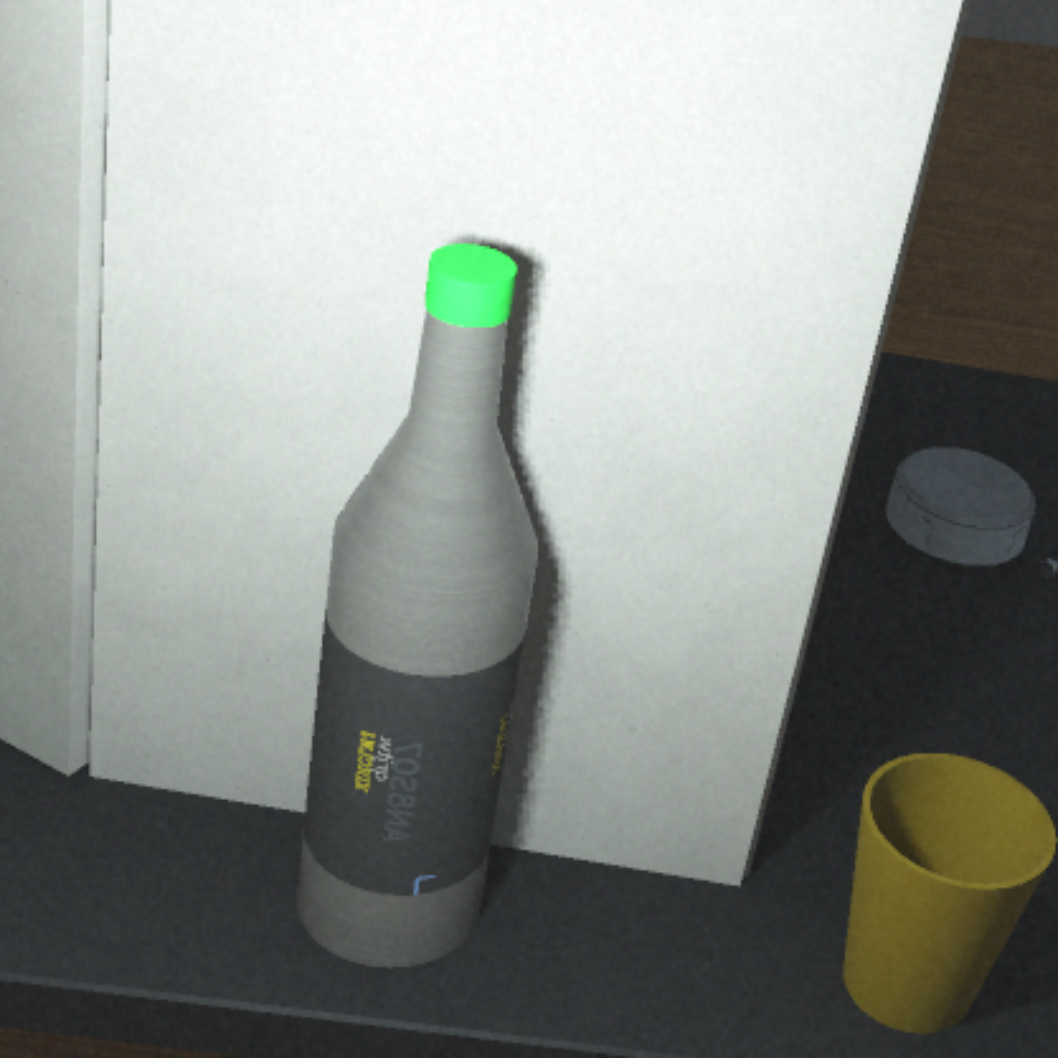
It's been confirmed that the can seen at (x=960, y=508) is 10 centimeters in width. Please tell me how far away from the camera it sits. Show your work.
True size: about 10.0 cm (from the question)
Edge pixels: (891, 488), (1028, 526)
Size in pixels = sqrt((1028 - 891)^2 + (526 - 488)^2) = 142 px
Focal length: about 1960 px
Distance from the camera = focal length * true size / size in pixels = 1960 * 10.0 / 142 = 138.0 cm
